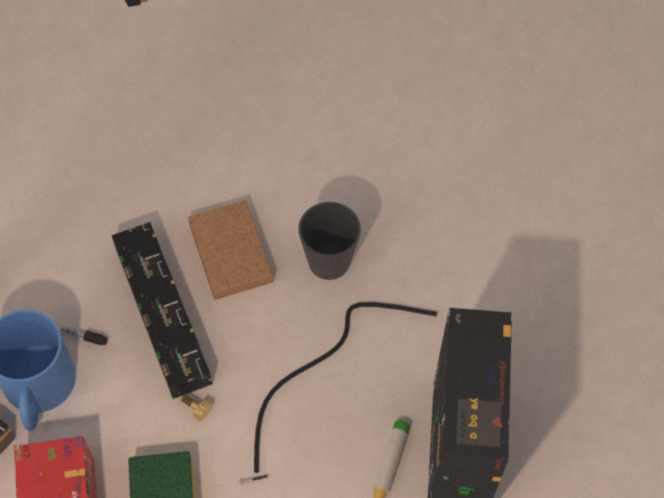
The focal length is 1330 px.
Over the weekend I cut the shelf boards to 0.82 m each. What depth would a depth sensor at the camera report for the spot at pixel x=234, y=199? The range from the camera to the spot at pixel x=234, y=199 is 1.59 m.
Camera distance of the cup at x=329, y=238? The camera sees the cup at x=329, y=238 at a depth of 1.56 m.
